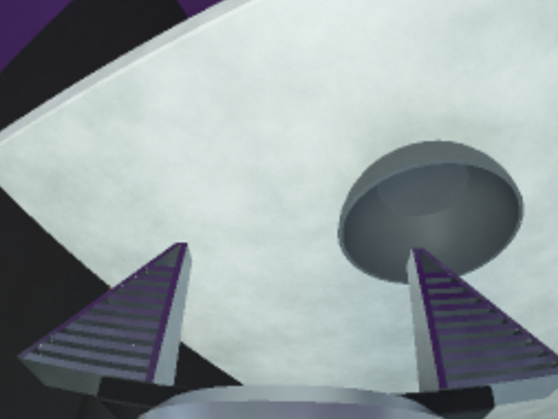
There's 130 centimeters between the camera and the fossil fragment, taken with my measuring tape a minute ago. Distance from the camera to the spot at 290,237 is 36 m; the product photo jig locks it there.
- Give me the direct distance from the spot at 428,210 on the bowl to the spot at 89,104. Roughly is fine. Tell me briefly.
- About 24 centimeters.
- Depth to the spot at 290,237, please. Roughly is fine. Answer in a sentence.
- Roughly 36 centimeters. The 36 m figure must have the wrong number or unit.
